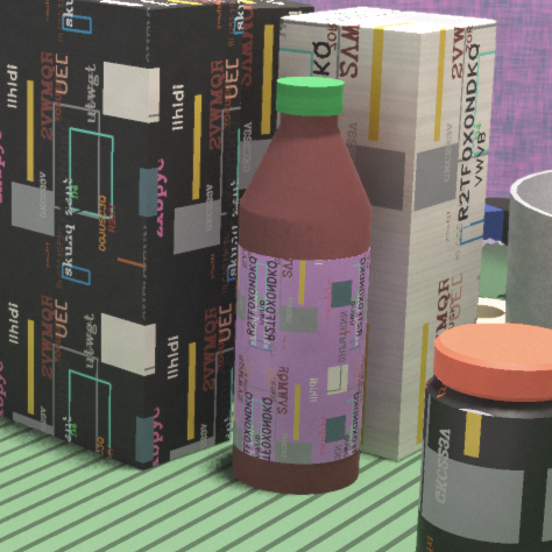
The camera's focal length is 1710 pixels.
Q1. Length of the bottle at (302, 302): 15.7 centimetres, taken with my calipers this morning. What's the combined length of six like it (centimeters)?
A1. 94.2

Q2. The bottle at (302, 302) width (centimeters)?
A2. 4.8

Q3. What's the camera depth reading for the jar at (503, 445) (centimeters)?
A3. 53.6

